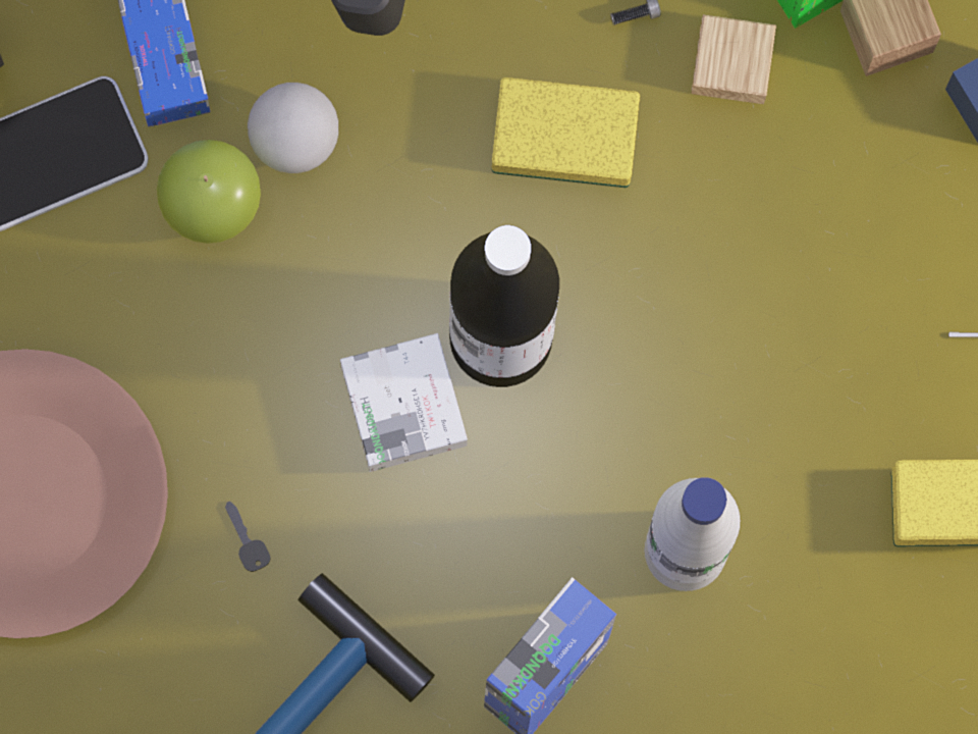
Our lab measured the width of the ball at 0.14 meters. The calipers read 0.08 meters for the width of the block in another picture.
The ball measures 0.14 meters across.
